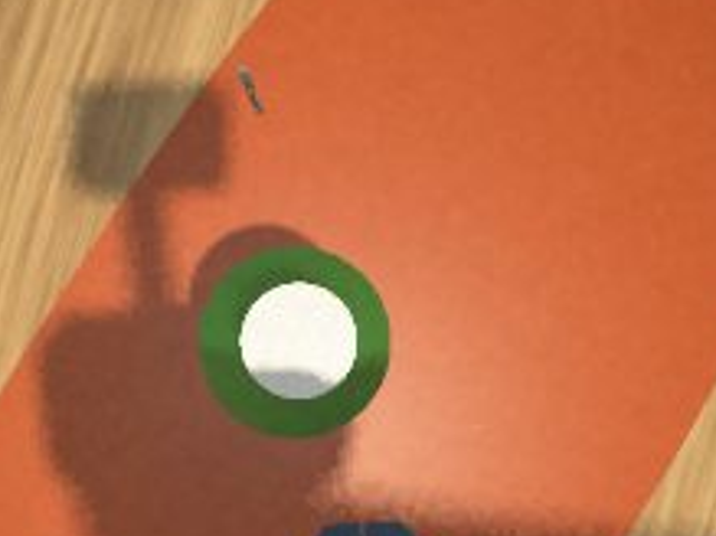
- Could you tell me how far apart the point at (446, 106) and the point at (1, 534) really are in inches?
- 11.4 inches.
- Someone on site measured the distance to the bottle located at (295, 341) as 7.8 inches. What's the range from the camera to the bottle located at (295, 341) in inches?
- 7.8 inches.
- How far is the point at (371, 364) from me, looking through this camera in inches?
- 9.1 inches.
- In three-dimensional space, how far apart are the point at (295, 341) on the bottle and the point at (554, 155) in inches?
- 8.3 inches.
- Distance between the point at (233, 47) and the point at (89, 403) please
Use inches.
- 7 inches.
